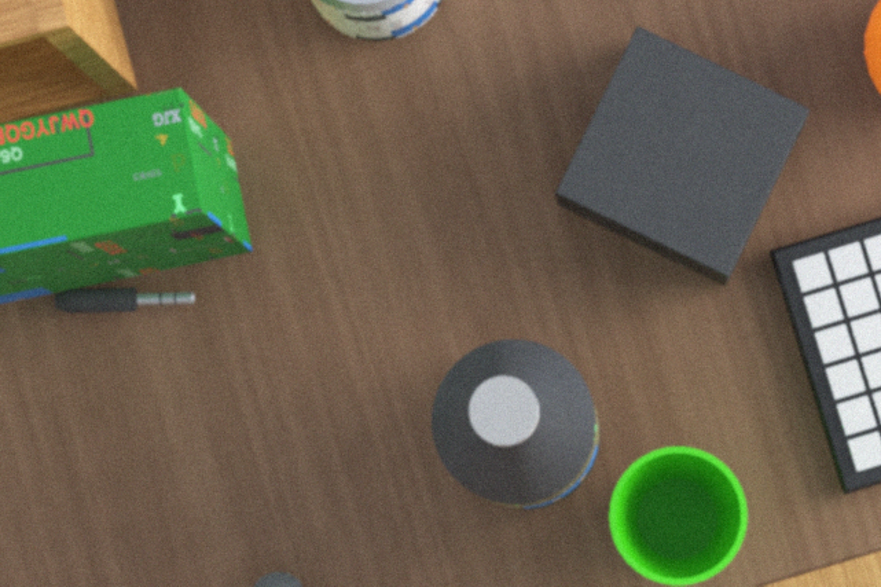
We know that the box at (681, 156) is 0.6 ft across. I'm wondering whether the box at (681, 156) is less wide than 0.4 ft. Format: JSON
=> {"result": false}
